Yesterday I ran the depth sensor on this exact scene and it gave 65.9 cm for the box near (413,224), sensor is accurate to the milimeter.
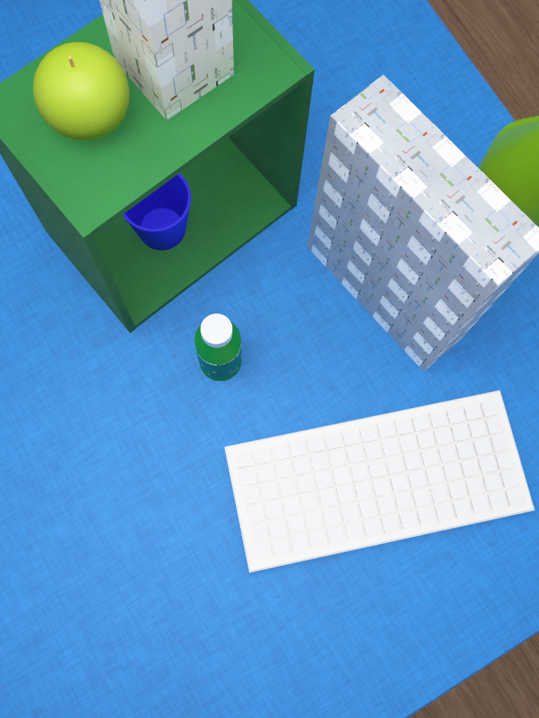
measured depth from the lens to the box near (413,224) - 65.9 cm
